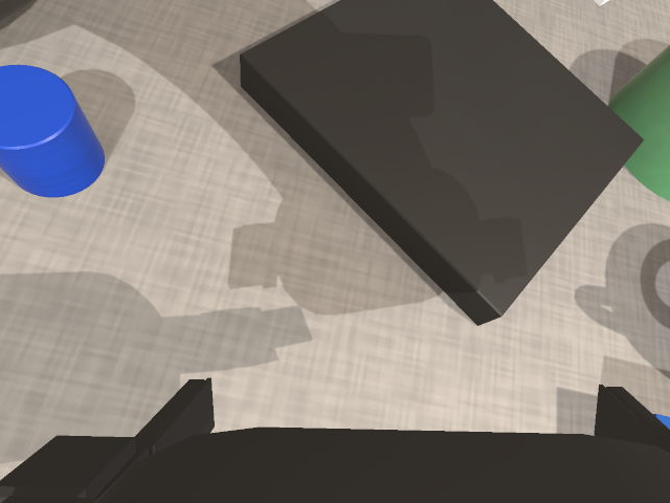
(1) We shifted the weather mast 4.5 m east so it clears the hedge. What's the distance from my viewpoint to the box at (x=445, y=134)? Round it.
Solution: 0.21 m
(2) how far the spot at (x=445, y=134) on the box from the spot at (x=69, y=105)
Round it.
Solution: 0.16 m
